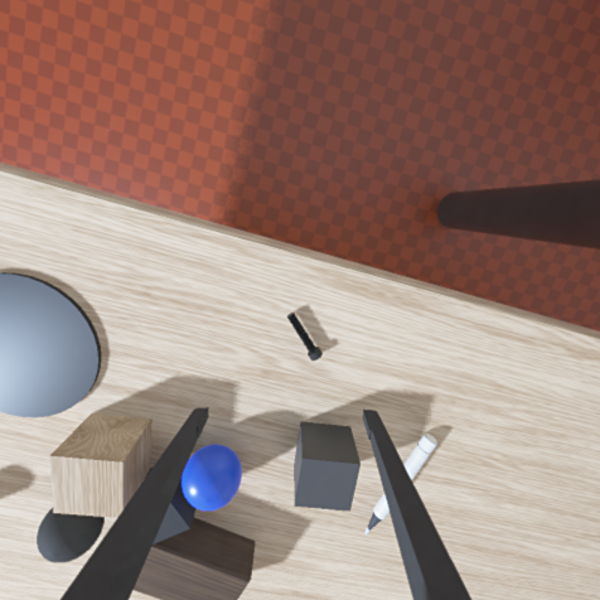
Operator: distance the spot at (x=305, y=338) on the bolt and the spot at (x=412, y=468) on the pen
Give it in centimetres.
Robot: 12.8
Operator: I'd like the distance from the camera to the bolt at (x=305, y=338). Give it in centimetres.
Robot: 21.8
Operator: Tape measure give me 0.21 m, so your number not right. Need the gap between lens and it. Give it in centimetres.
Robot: 21
